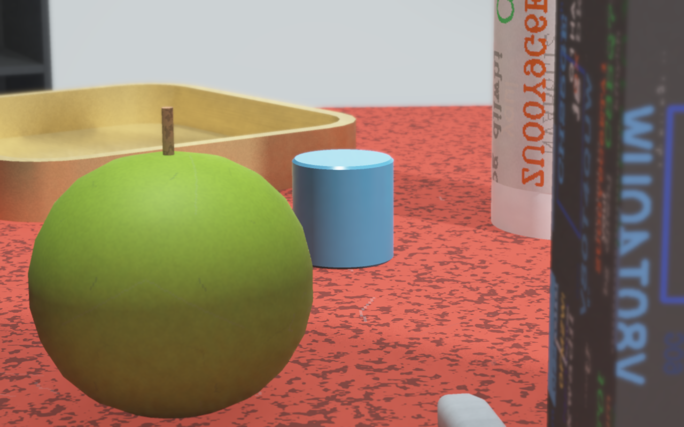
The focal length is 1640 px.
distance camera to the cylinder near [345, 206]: 47.7 centimeters.
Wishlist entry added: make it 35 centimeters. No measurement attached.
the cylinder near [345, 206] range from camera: 47.7 centimeters.
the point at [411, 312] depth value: 43.5 centimeters.
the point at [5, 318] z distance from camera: 43.2 centimeters.
